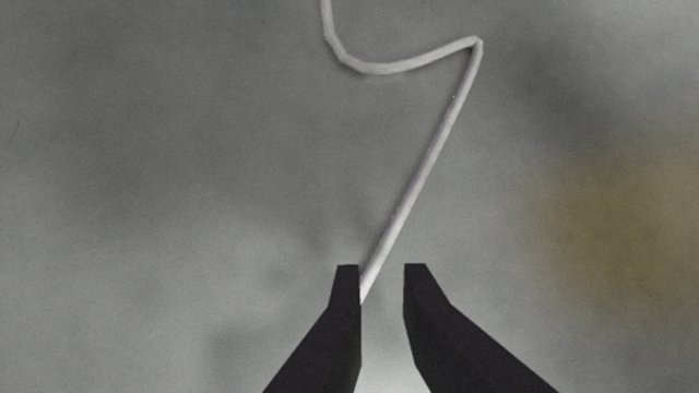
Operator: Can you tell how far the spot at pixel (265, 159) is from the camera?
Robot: About 14.7 cm.
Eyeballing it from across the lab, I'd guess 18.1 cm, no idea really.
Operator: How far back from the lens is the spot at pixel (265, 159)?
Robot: Looks like 14.7 cm.
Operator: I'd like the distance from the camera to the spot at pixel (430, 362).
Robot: The depth is 8.5 cm.
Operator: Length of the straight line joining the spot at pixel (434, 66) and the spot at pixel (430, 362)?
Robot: It's about 14.4 cm.
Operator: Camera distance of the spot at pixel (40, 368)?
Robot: Around 11.7 cm.
